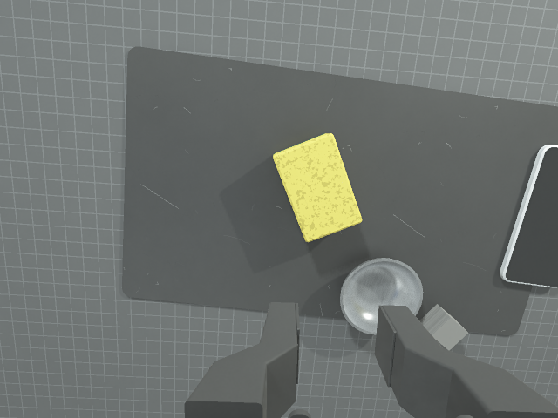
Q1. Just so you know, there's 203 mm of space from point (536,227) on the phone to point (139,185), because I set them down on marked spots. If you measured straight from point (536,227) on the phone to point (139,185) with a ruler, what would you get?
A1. 203 mm

